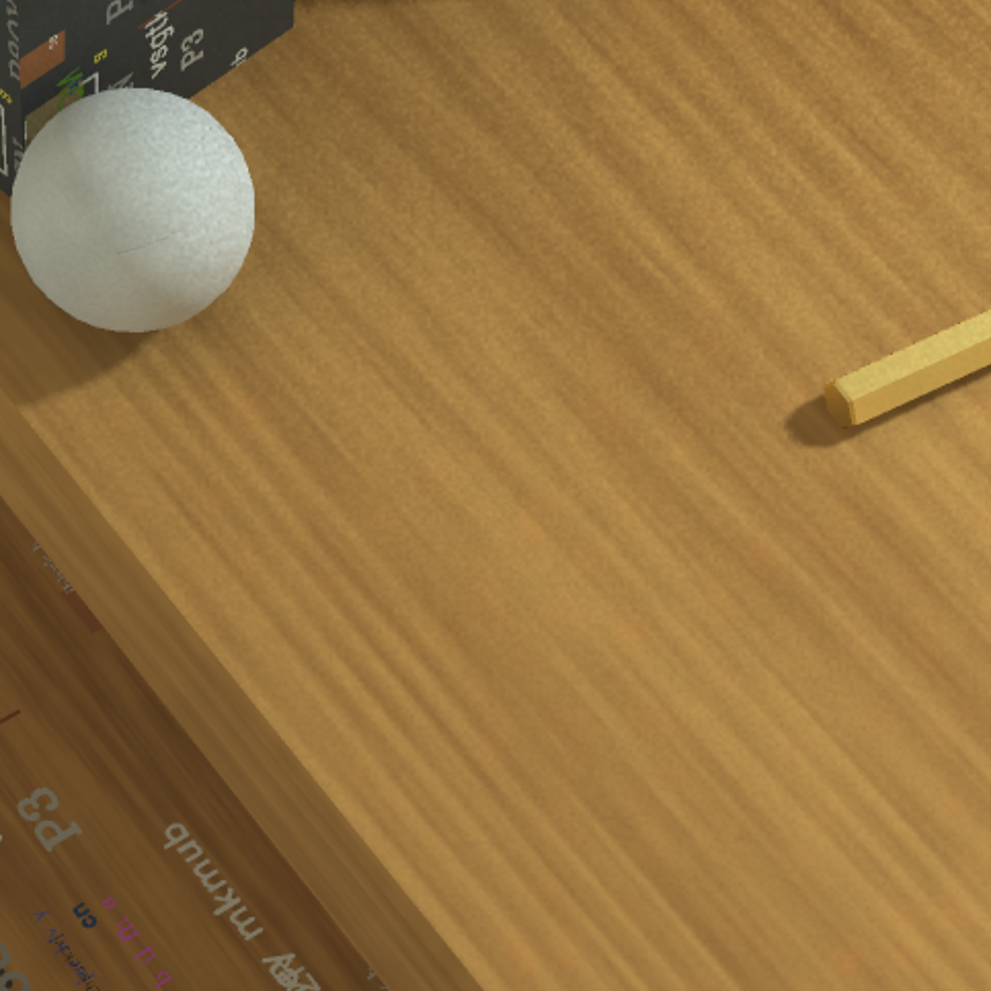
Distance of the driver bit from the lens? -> The camera is 22.5 in from the driver bit.
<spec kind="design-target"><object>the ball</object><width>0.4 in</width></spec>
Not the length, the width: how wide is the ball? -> I'd put it at 1.5 in.
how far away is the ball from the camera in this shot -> About 21.9 in.
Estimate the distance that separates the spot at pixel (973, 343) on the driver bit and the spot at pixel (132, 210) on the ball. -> Close to 5.5 in.
